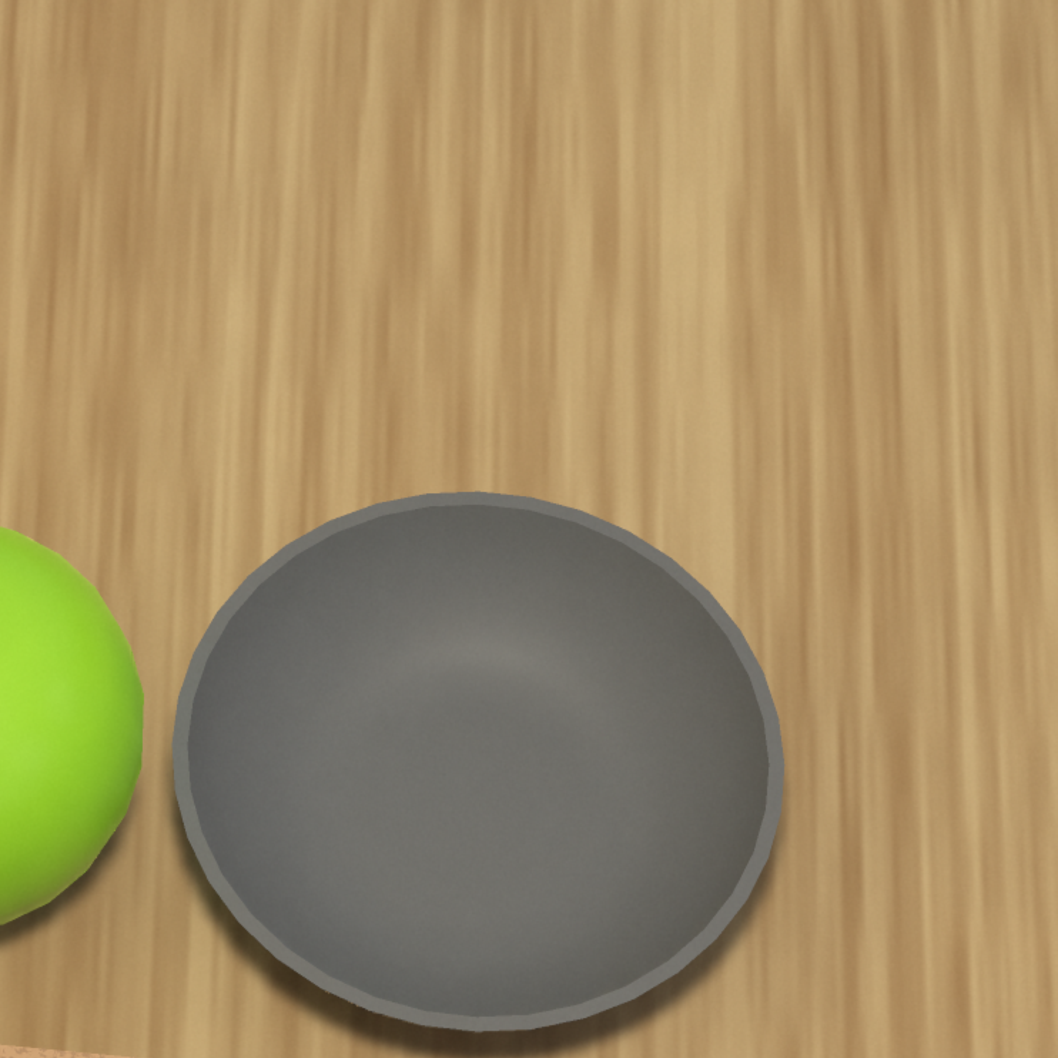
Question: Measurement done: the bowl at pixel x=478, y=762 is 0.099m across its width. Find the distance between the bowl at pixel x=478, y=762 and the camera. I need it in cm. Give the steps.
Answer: Real span = 9.9 cm, as given
Endpoints: (173, 762), (783, 762)
Span in pixels = 783 - 173 = 610 px
Focal length: about 5920 px
Distance = focal length * real span / span in pixels = 5920 * 9.9 / 610 = 96.1 cm
